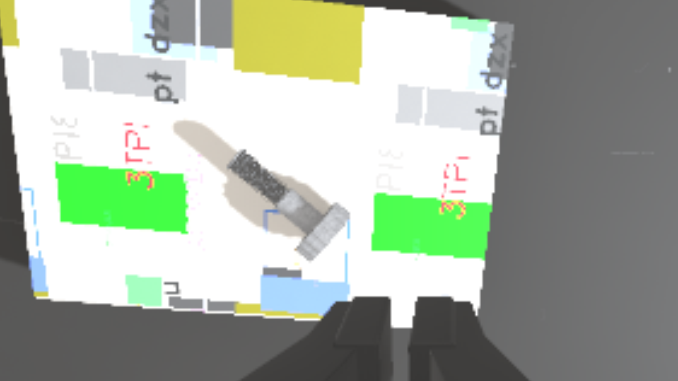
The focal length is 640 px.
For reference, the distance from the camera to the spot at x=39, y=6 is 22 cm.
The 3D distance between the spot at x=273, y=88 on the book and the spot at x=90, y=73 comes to 5.6 cm.
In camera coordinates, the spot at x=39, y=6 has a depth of 22 cm.
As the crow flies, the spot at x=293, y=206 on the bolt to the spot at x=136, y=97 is 6 cm.
